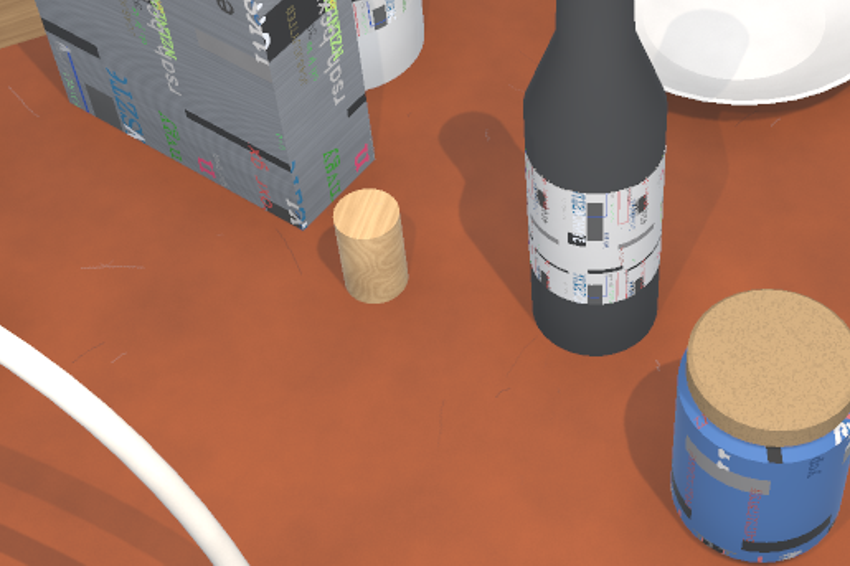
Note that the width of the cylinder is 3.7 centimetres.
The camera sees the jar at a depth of 74.3 centimetres.
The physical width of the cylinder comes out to 3.7 centimetres.
